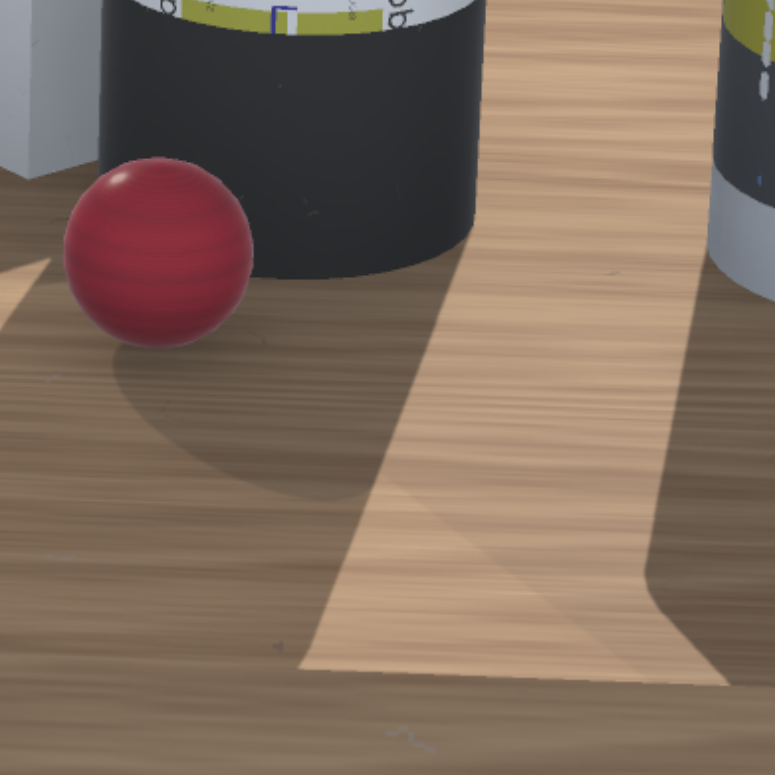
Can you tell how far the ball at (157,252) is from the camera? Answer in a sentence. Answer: Seen from the camera, the ball at (157,252) lies at a depth of 0.799 m.
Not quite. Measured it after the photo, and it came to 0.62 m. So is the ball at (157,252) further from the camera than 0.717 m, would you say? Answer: no
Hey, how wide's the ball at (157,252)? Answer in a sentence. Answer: The ball at (157,252) measures 0.021 m across.
